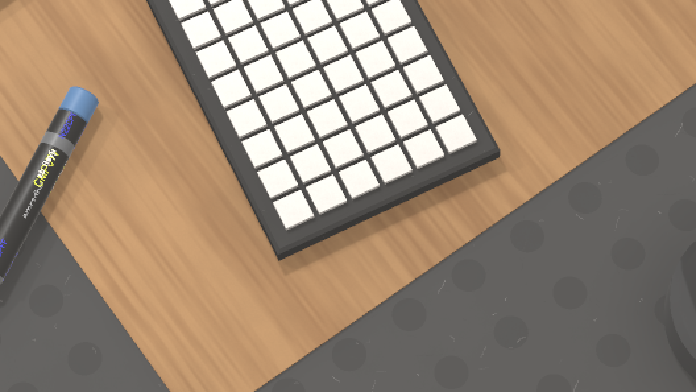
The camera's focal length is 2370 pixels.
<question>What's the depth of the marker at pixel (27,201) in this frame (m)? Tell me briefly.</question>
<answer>1.23 meters.</answer>
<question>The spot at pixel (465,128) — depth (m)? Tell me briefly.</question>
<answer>Roughly 1.25 meters.</answer>
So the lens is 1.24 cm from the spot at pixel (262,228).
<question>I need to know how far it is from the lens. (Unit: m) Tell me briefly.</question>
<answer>I think there's been a mix-up: it looks like 1.24 meters, not 1.24 cm.</answer>
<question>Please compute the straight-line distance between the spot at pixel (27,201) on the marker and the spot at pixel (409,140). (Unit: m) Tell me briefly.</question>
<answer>I'd say 0.2 meters.</answer>
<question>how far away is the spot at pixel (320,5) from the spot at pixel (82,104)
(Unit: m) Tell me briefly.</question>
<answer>I'd say 0.14 meters.</answer>
